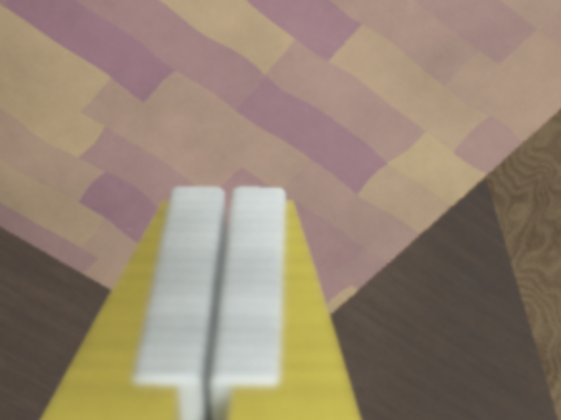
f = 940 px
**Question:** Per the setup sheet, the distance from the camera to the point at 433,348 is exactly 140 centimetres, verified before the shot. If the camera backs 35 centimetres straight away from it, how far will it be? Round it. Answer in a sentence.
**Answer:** It works out to 175 centimetres.

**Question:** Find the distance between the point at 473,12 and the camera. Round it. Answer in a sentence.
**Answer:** Seen from the camera, the point at 473,12 lies at a depth of 40 centimetres.

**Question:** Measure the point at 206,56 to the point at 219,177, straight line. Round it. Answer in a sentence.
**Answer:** As the crow flies, the point at 206,56 to the point at 219,177 is 7 centimetres.

